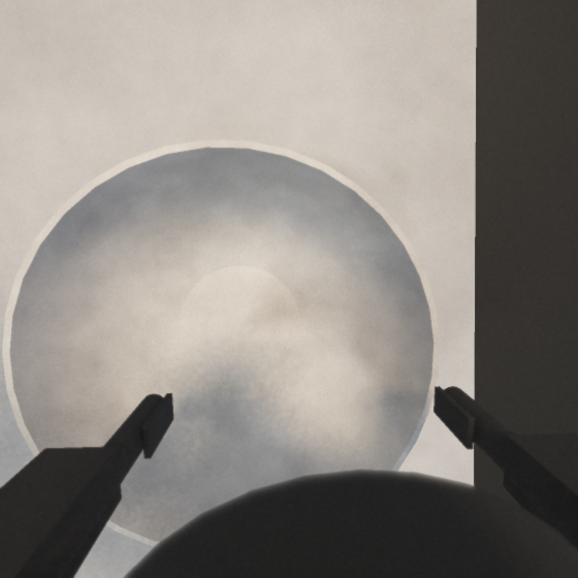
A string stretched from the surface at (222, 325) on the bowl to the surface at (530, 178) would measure 23 cm.
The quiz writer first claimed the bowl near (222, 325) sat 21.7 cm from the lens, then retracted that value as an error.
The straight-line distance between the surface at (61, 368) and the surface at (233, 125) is 16.9 cm.
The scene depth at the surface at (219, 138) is 22 cm.
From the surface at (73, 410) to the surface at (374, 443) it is 15.8 cm.
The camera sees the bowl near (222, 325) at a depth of 23.3 cm.
